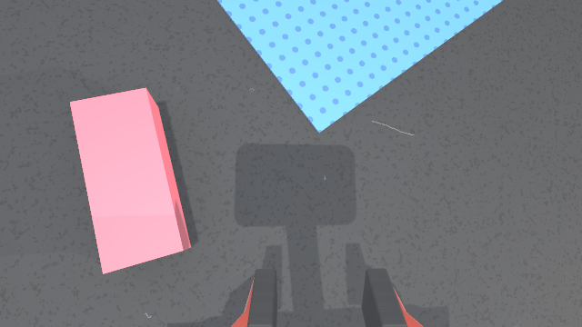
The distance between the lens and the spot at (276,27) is 194 millimeters.
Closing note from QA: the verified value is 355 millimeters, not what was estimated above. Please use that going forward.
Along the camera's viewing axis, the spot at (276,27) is 355 millimeters out.
